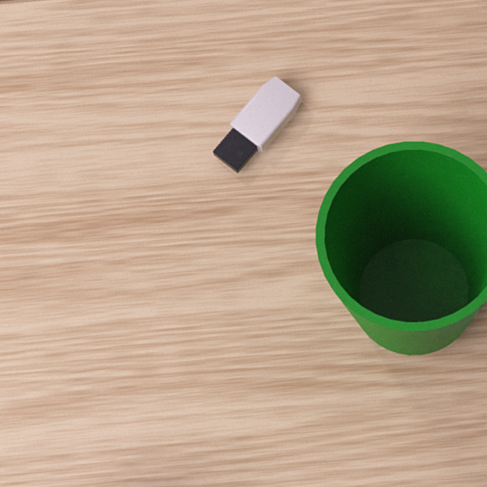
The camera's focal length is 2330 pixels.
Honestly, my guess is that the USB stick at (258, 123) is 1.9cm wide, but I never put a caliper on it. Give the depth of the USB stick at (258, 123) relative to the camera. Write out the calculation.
True size ≈ 1.6 cm
Endpoints: (240, 110), (273, 138)
Apparent size = √((273 - 240)² + (138 - 110)²) = 43 px
Distance = focal length · true size / apparent size = 2330 · 1.6 / 43 = 86.7 cm
